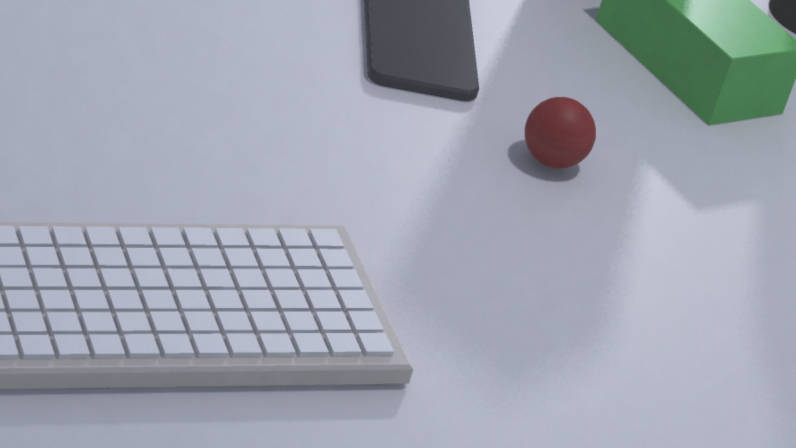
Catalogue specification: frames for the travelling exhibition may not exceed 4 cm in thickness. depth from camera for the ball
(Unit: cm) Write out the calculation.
Physical span ~ 4.3 cm
Endpoints: (525, 132), (595, 132)
Span in pixels = 595 - 525 = 70 px
Focal length ~ 2680 px
Distance from the camera = focal length * physical span / span in pixels = 2680 * 4.3 / 70 = 164.6 cm
